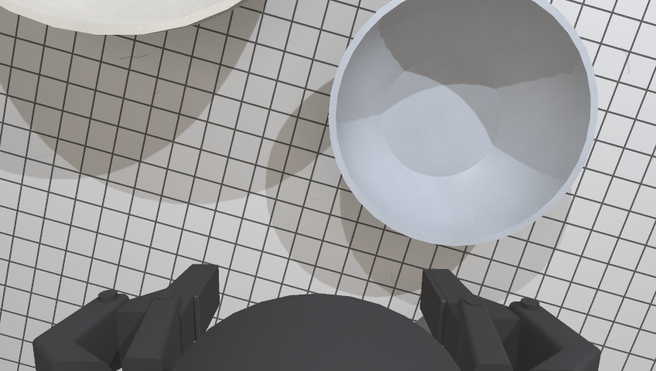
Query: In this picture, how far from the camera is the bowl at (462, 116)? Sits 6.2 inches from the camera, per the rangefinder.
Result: 6.2 inches
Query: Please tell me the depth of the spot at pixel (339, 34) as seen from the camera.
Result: ~6.2 inches
